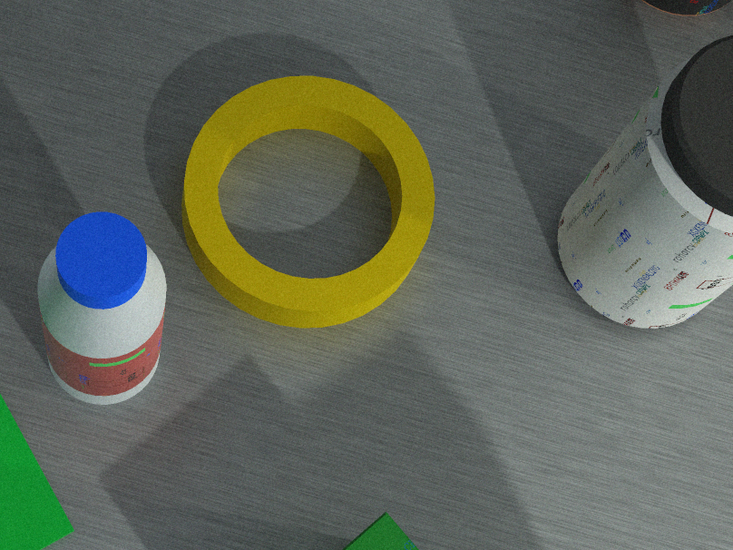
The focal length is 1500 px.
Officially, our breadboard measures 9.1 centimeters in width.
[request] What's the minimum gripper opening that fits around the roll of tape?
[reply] 10.2 centimeters
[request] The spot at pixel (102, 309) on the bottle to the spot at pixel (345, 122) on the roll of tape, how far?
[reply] 17.4 centimeters
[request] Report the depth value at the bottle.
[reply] 50.2 centimeters
